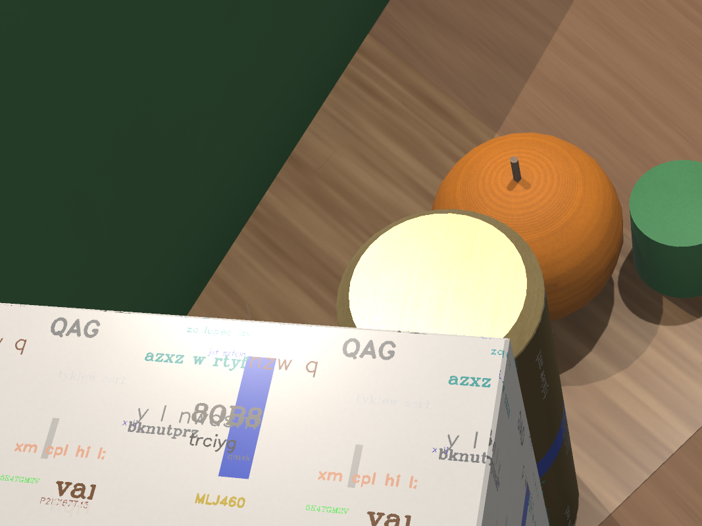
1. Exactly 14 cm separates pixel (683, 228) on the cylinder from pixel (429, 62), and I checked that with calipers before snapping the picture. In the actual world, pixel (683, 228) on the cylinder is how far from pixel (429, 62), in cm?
14 cm.
